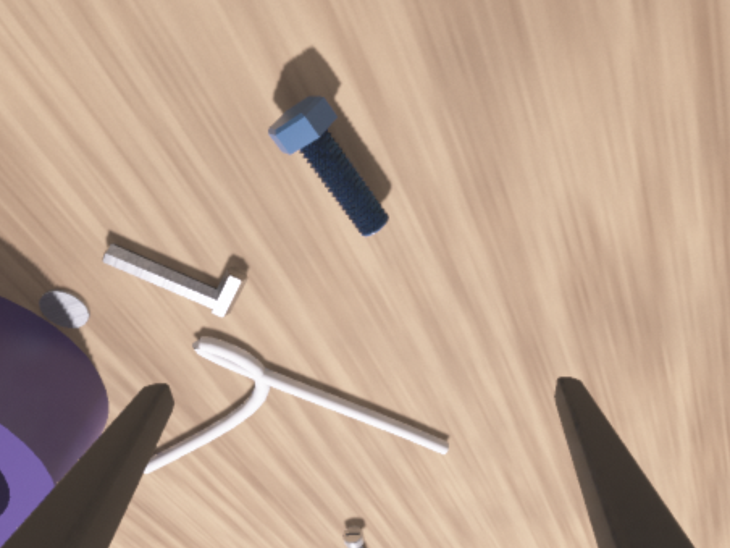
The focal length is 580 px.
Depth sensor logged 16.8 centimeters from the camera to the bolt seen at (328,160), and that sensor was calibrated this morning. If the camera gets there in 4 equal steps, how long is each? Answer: 4.2 centimeters.
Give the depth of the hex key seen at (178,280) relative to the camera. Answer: Approx. 20.3 centimeters.
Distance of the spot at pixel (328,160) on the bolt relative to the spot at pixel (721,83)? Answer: Approx. 11.4 centimeters.
